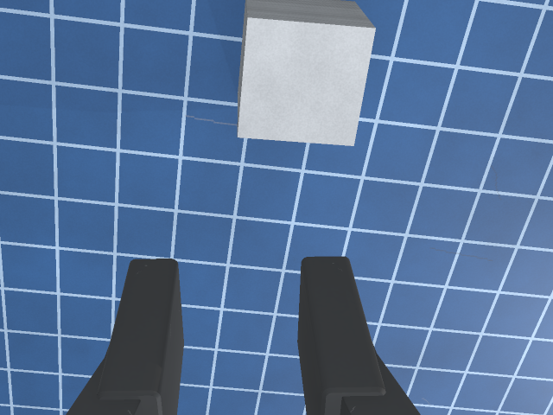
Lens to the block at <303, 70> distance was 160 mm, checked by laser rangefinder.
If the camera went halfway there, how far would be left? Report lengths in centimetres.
8 centimetres
